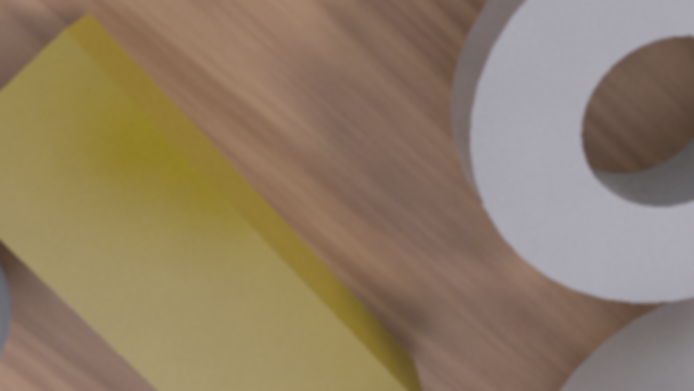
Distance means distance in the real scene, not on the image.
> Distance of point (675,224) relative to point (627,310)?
About 3.4 cm
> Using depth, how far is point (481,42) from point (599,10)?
About 2.1 cm
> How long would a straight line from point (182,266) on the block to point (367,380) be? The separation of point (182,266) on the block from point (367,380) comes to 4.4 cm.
4.4 cm
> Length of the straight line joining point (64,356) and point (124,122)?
About 6.8 cm
